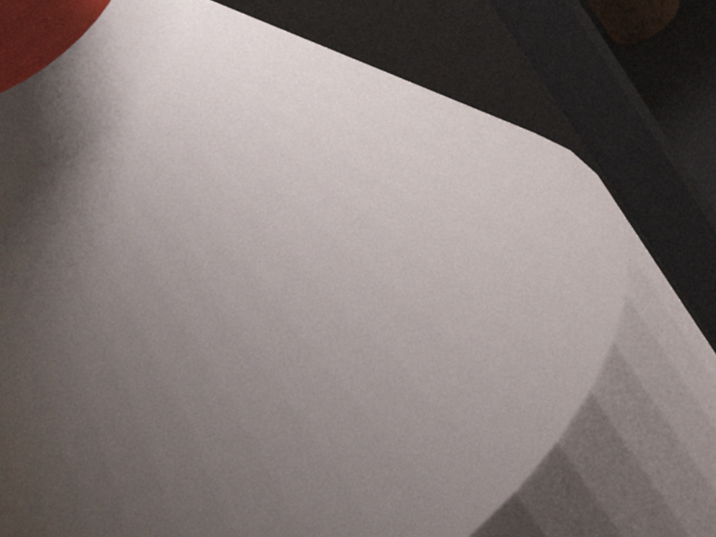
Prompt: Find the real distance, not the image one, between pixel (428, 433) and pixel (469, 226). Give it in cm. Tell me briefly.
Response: It's about 2.5 centimetres.

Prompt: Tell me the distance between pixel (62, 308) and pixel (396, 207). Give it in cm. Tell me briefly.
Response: Estimated: 3.9 centimetres.

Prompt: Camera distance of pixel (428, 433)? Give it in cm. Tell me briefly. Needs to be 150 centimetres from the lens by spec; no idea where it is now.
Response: About 47.1 centimetres.

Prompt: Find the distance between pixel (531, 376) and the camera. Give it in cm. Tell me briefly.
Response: 47.6 centimetres, roughly.

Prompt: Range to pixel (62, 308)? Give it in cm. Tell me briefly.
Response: Close to 47.1 centimetres.

